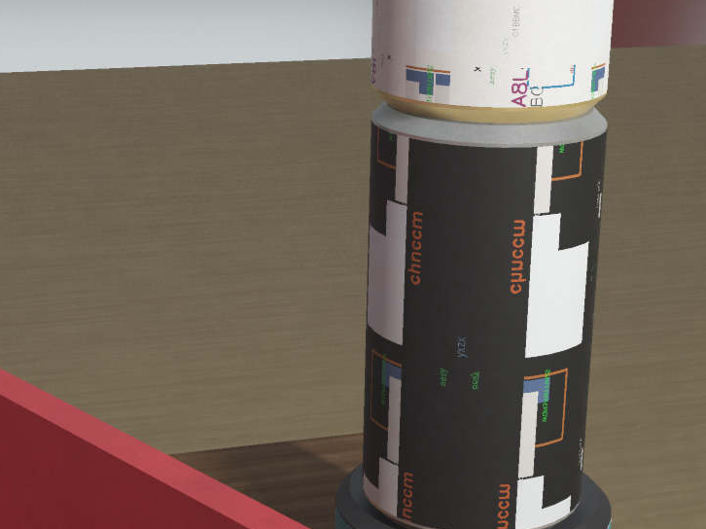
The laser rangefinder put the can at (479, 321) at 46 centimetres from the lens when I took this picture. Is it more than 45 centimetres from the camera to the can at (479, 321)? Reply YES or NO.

YES

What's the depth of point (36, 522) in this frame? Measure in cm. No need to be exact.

48

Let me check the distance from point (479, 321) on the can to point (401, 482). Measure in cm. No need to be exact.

6

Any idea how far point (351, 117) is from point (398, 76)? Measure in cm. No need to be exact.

402

